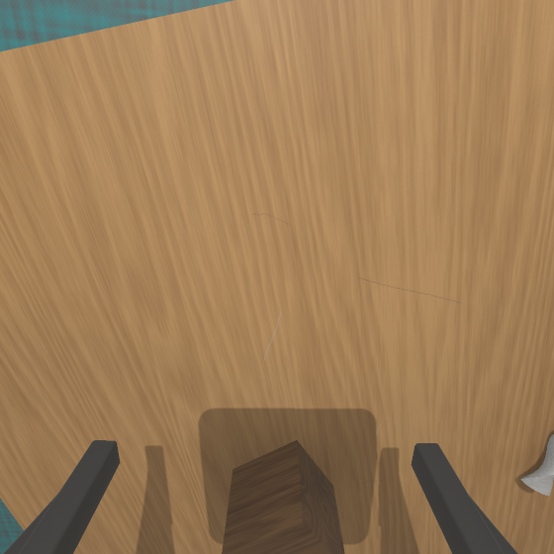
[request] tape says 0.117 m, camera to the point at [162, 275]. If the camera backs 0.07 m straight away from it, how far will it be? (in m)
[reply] 0.187 m
